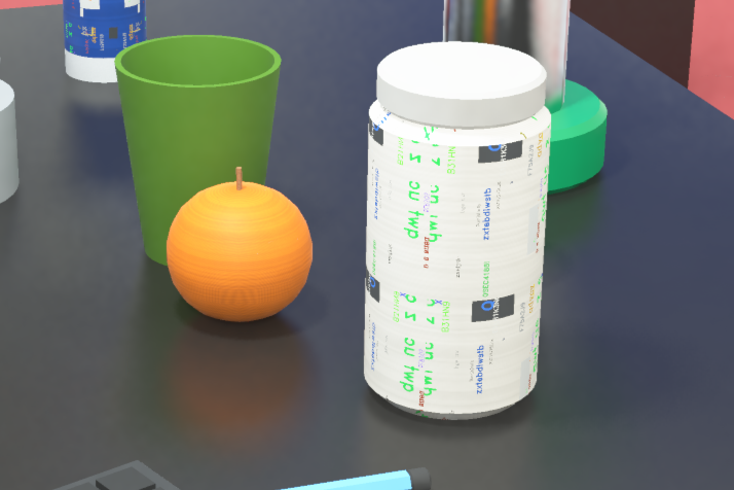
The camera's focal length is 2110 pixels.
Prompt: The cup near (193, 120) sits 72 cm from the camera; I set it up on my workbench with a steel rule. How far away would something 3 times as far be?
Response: 216 cm.

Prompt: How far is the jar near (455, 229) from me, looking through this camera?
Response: 61.9 cm.

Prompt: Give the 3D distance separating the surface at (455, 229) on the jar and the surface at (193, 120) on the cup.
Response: 13.7 cm.

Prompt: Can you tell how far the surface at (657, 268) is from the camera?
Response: 75.9 cm.

